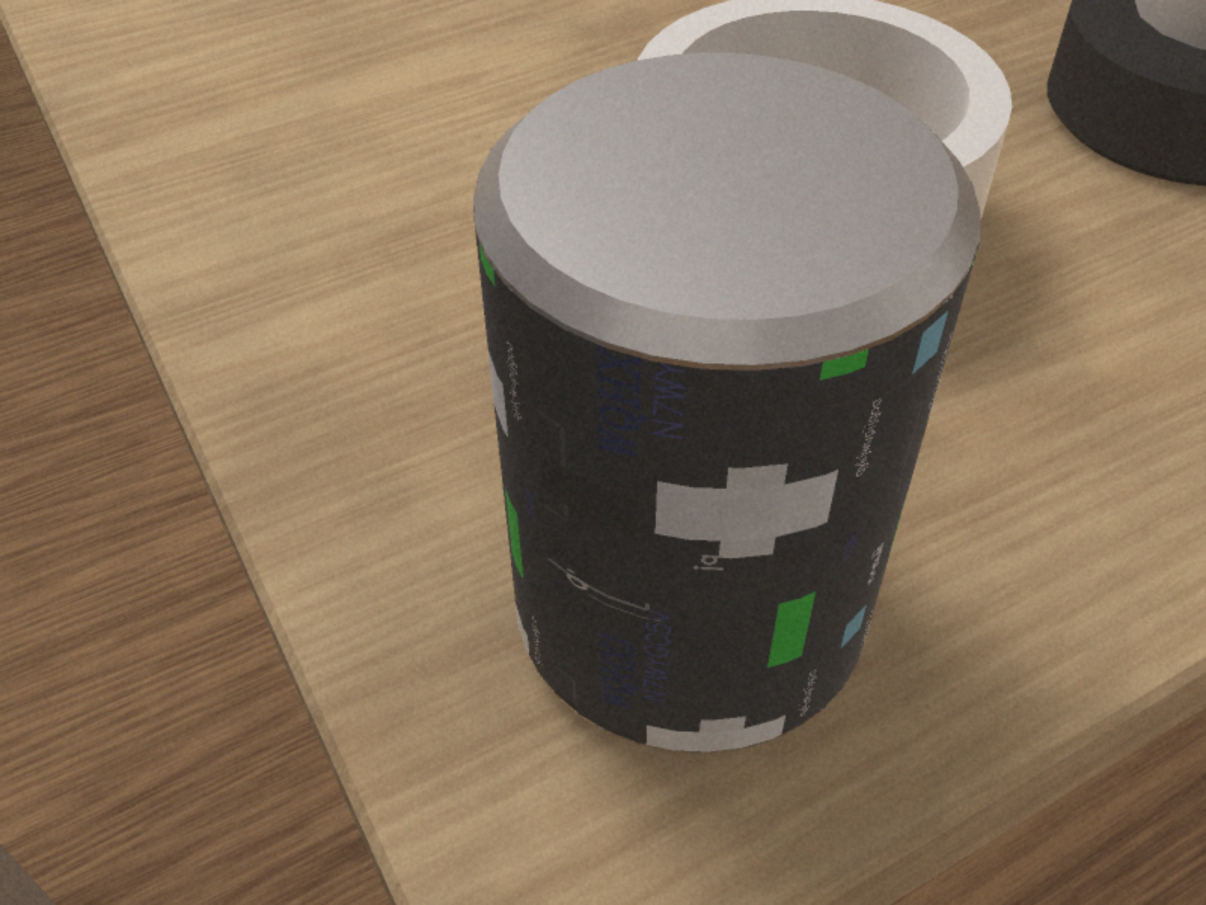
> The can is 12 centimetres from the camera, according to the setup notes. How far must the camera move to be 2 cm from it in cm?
10 cm
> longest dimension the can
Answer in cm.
9.9 cm
